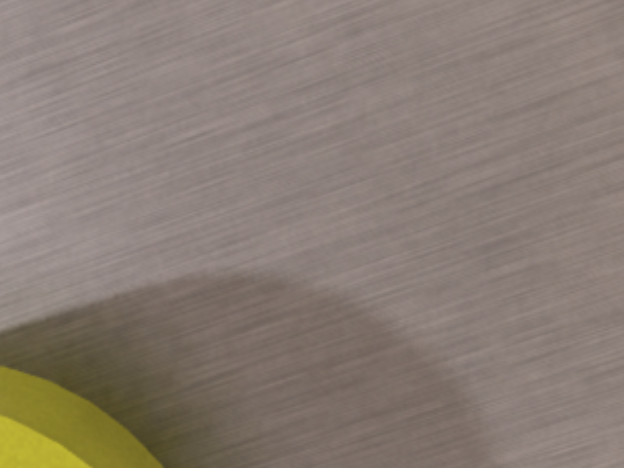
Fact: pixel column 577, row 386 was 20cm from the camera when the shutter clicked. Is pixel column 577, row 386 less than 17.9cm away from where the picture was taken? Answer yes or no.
No
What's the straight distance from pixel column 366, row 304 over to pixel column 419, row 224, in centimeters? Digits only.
1.4
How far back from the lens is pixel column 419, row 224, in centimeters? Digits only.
19.8
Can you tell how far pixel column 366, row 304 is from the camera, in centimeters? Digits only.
19.9
